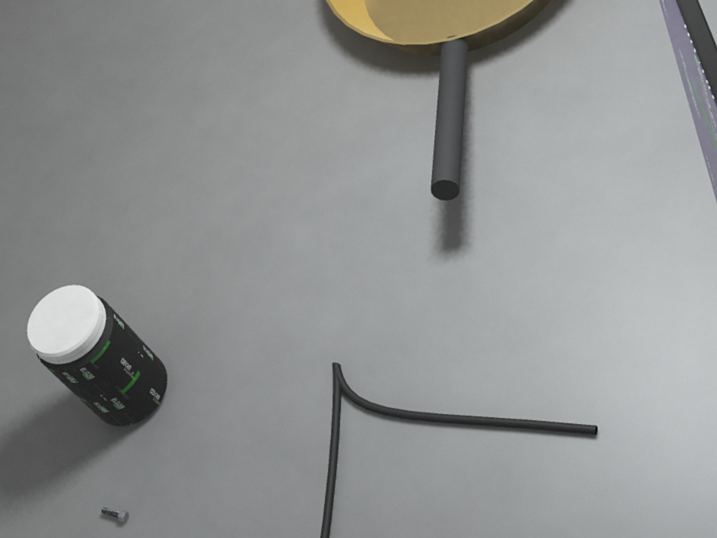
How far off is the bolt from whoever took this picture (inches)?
~46.4 inches
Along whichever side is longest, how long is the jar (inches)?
~5.1 inches
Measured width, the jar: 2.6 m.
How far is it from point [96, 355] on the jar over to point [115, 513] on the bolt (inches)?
~5.1 inches
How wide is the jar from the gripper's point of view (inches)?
That 2.6 m doesn't fit this picture. I'd estimate 2.6 inches.
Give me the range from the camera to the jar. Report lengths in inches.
~45 inches
